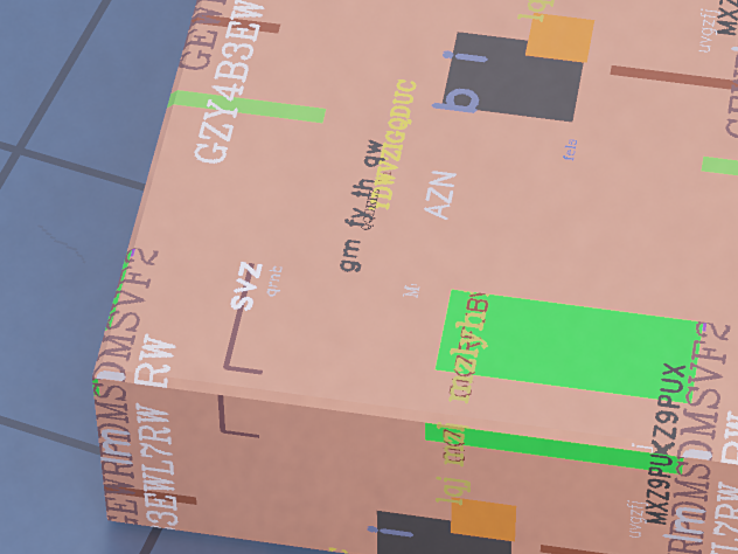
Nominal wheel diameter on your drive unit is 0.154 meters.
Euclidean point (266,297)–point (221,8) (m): 0.042
